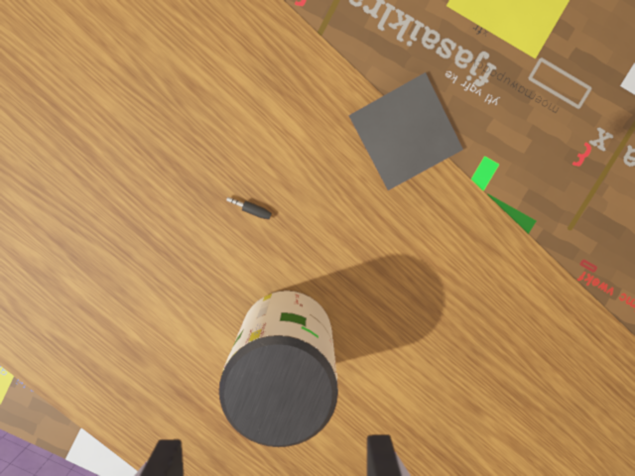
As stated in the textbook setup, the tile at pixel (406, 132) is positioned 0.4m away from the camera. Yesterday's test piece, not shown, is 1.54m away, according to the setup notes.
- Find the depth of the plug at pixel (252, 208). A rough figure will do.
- Roughly 0.4m.
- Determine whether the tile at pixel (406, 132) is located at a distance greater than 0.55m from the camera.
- No.
